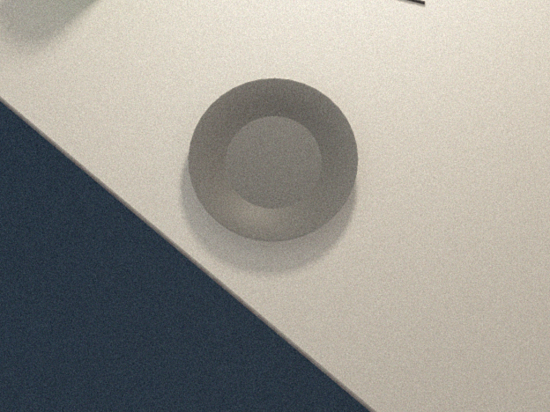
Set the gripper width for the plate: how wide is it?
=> 0.21 meters
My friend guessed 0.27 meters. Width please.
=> 0.21 meters
